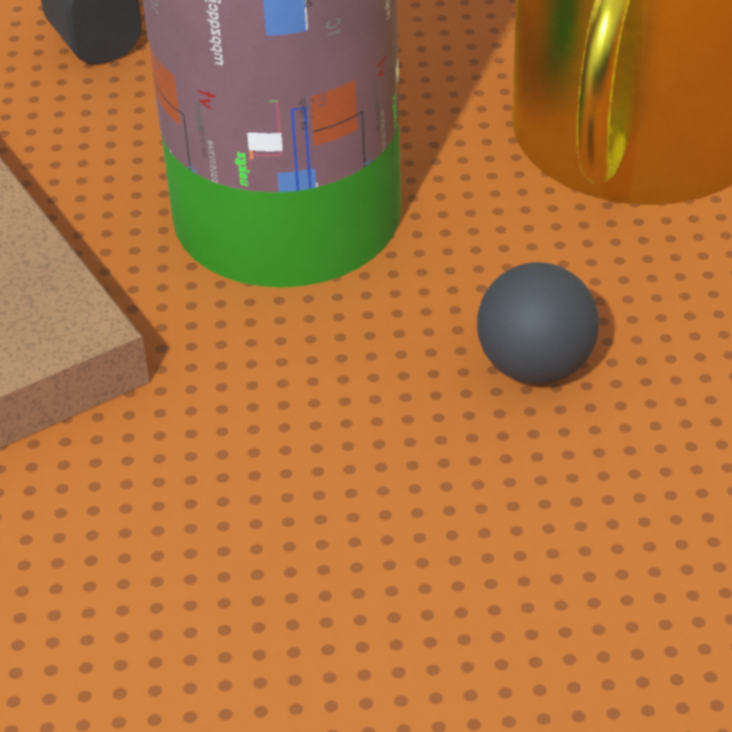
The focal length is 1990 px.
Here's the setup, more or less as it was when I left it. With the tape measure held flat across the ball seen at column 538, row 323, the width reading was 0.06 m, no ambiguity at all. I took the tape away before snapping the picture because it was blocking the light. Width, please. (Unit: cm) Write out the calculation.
Actual size: about 6.0 cm (as stated)
Answer: 6.0 cm
